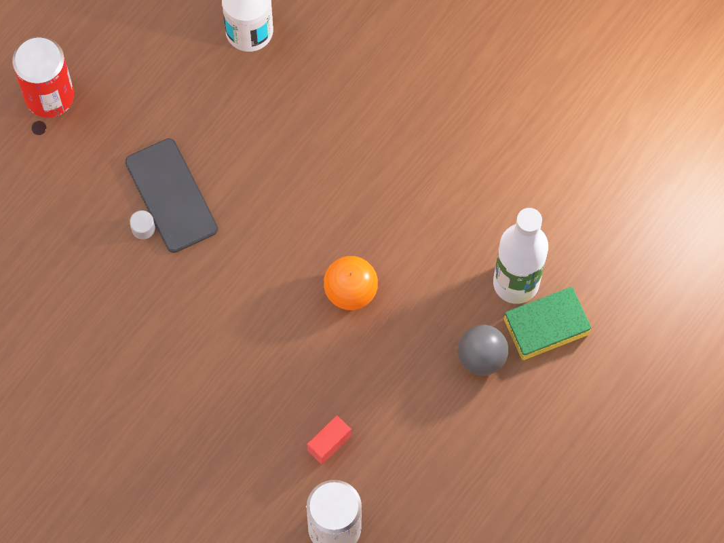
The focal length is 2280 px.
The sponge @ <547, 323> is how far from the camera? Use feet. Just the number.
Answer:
9.5
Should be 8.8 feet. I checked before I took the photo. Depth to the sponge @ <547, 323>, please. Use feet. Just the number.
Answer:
8.8
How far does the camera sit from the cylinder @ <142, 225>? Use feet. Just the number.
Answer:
8.9
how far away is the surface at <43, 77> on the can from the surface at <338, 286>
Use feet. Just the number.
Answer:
1.4
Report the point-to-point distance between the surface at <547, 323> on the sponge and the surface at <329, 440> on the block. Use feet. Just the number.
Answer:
1
